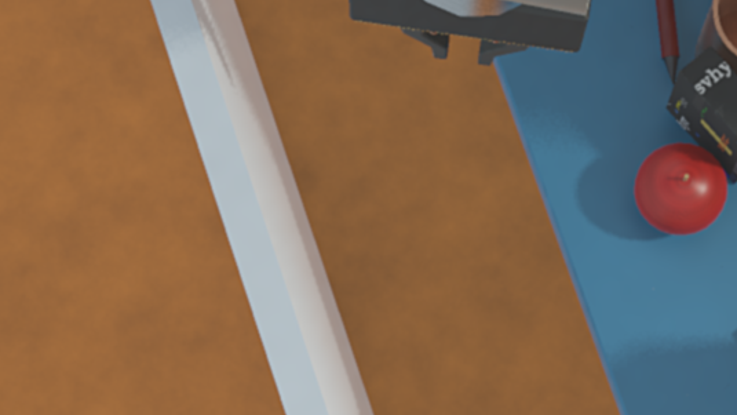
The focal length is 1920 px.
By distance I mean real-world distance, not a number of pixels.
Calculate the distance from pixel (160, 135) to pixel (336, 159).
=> 0.6 feet
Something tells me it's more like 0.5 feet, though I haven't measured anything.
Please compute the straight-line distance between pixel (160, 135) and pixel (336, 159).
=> 0.6 feet
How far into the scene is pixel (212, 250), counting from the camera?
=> 6.6 feet
